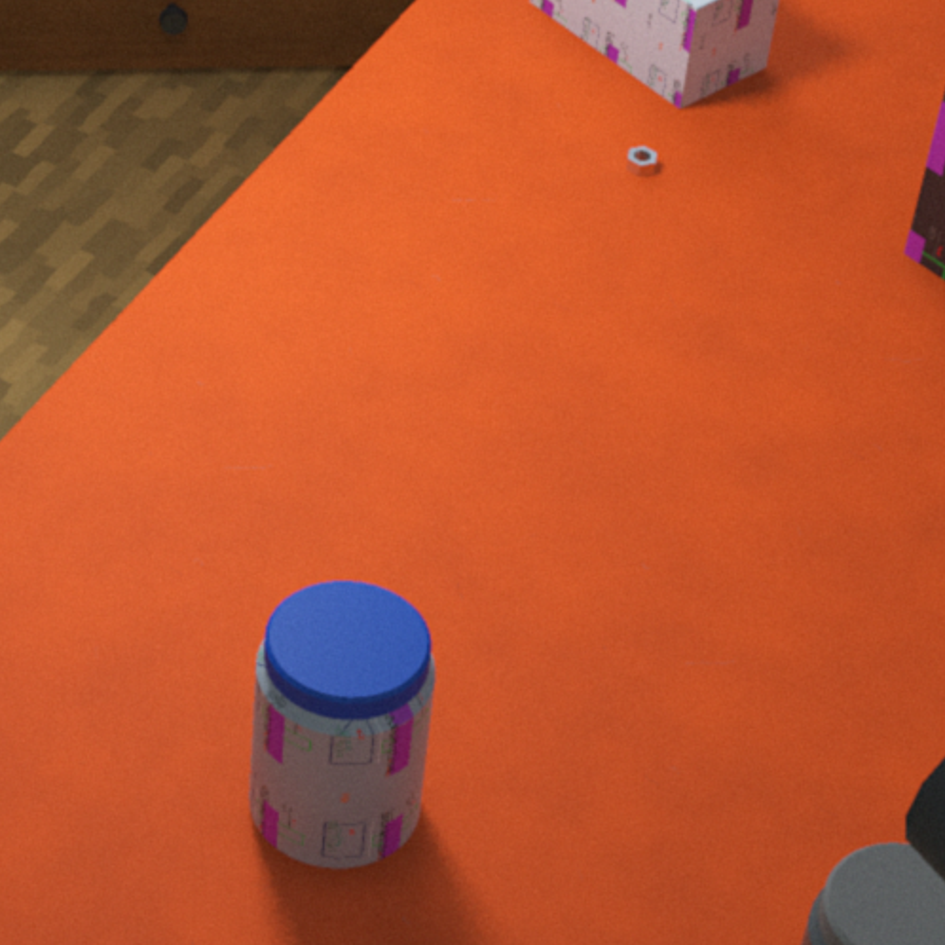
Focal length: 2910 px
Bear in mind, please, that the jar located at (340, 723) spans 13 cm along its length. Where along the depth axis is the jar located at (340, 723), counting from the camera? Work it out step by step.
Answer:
True span = 13.0 cm (from the question)
Opposite edges: (328, 867), (353, 581)
Apparent span = √((353 − 328)² + (867 − 581)²) = 287 px
Distance = focal length × true span / apparent span = 2910 × 13.0 / 287 = 131.8 cm
